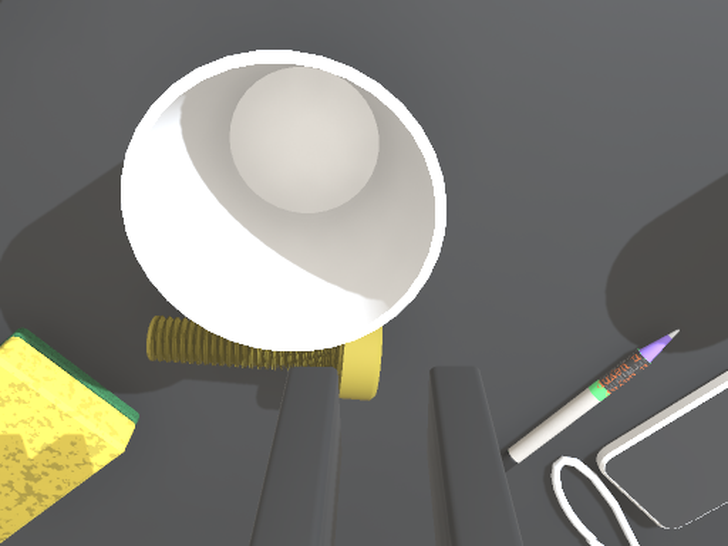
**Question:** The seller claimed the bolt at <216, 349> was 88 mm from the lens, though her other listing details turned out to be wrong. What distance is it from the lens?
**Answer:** Roughly 256 mm.

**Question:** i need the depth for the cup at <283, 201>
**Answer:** Roughly 248 mm.

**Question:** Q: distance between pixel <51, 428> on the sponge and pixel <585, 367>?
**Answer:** Roughly 249 mm.

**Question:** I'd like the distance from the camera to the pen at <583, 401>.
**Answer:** Roughly 296 mm.

